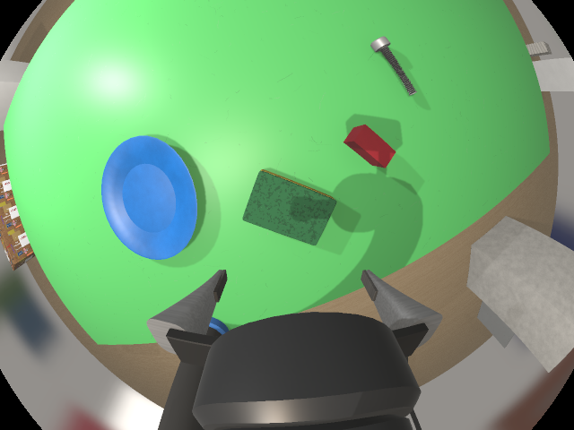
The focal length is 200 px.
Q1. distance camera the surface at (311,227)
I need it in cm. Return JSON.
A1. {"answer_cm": 28}

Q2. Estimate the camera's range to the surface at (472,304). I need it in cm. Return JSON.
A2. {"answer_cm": 154.3}

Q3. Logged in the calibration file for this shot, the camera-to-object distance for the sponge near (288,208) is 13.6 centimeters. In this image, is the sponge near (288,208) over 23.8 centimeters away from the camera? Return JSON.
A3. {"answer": false}

